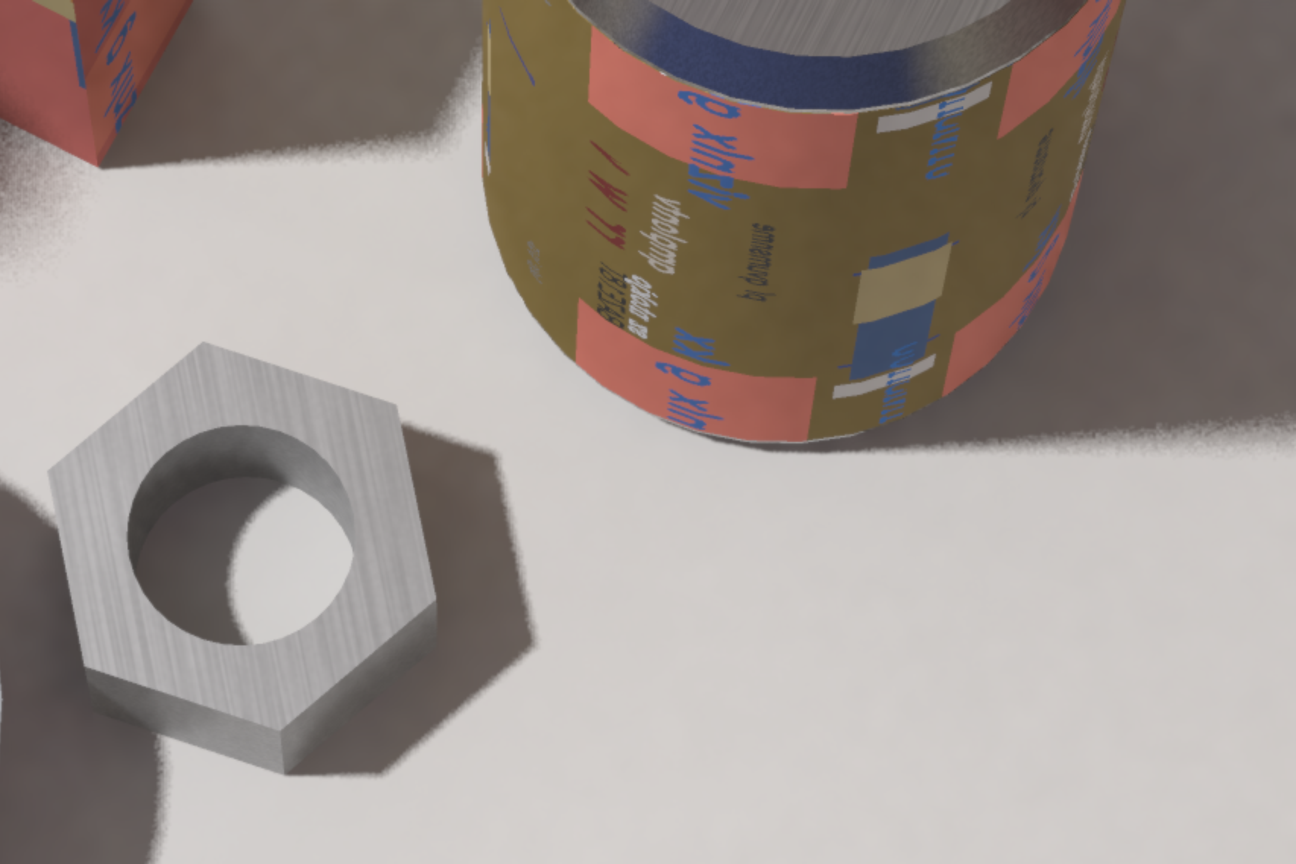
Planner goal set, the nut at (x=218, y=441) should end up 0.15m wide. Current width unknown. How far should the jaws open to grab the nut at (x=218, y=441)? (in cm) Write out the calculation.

Depth ≈ 81.1 cm
Edges: (70, 591), (420, 524)
Span in pixels = √((420 − 70)² + (591 − 524)²) = 356 px
Focal length ≈ 7540 px
True span = depth × span in pixels ÷ focal length = 81.1 × 356 ÷ 7540 = 3.8 cm
